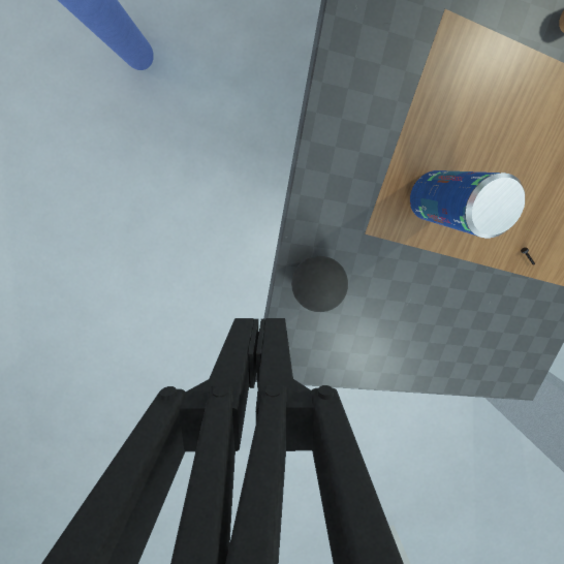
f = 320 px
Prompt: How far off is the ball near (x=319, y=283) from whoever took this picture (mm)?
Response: 385 millimetres

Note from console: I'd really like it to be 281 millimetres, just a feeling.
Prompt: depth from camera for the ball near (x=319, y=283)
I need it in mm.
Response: 385 millimetres

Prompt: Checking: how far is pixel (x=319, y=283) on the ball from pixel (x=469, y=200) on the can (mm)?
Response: 178 millimetres

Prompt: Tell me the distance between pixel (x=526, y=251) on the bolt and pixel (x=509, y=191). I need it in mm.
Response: 215 millimetres

